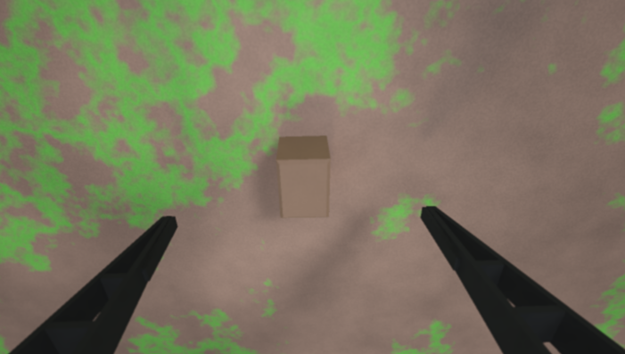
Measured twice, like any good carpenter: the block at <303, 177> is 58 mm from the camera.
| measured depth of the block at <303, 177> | 58 mm |
